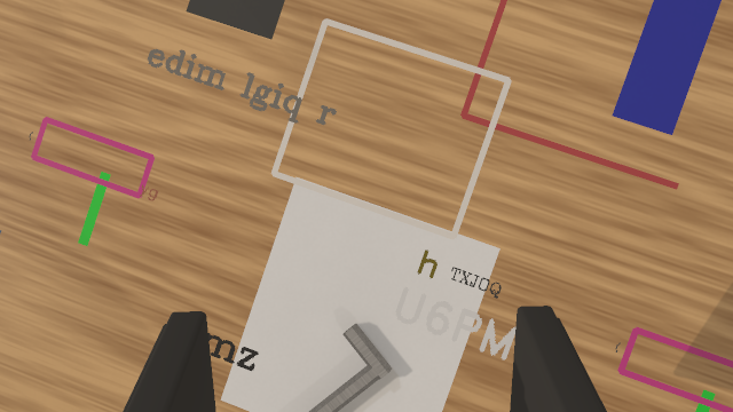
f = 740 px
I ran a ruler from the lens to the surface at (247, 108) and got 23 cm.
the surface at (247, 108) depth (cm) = 23
